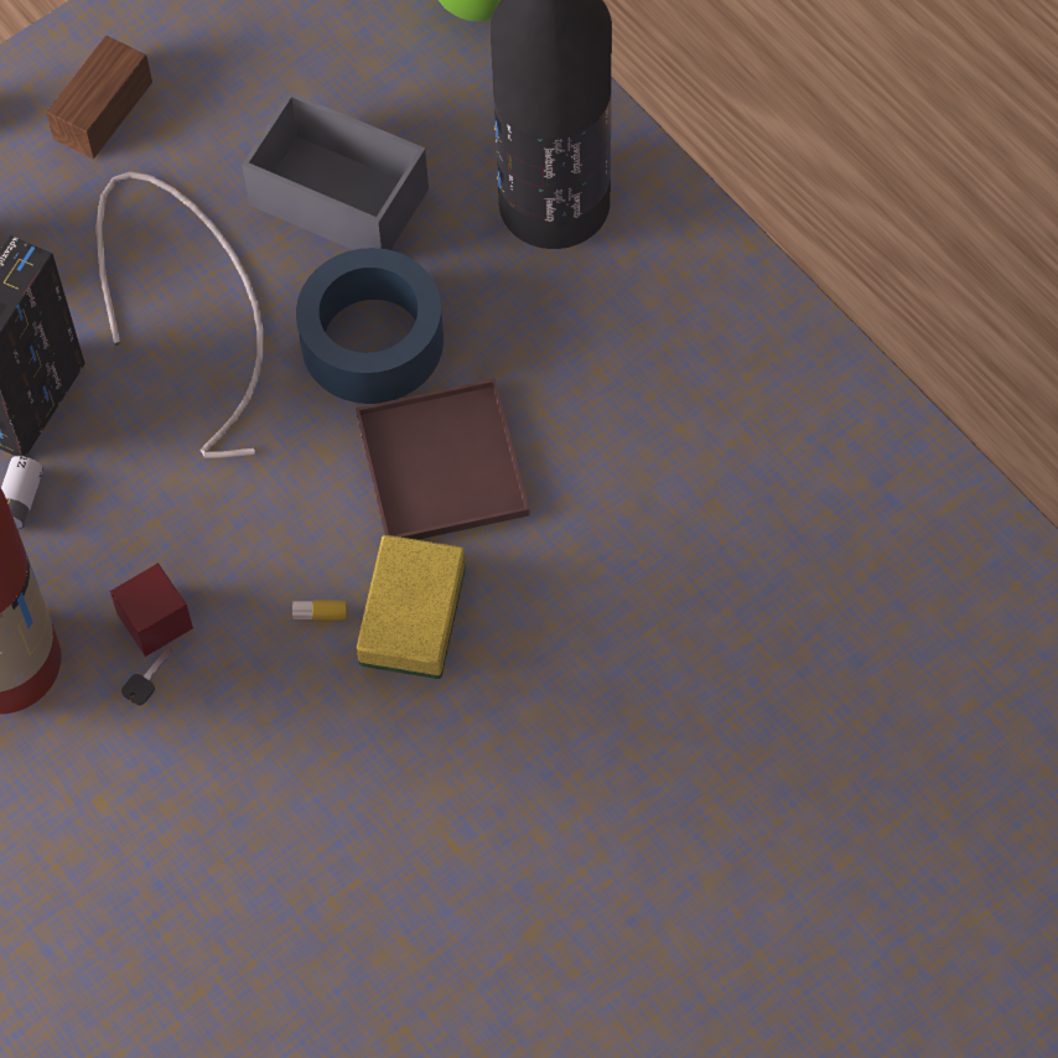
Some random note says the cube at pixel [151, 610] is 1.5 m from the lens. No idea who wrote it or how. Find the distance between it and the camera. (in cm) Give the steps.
True span ≈ 4.6 cm
Edge pixels: (125, 625), (178, 593)
Span in the image = √((178 - 125)² + (625 - 593)²) = 62 px
Focal length ≈ 3080 px
Distance = focal length × true span / span in the image = 3080 × 4.6 / 62 = 228.5 cm
